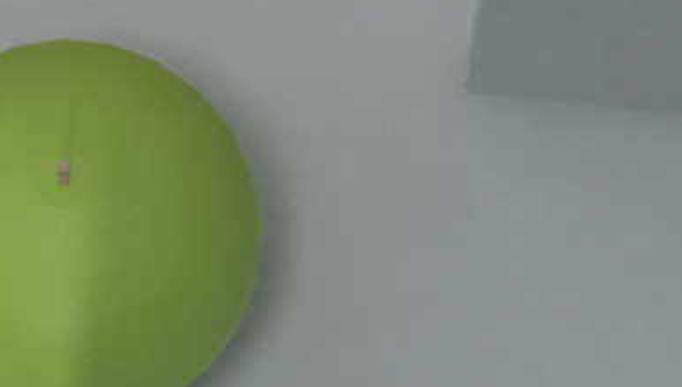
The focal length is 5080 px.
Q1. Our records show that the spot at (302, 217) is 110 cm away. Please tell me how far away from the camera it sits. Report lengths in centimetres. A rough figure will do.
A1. 110 cm

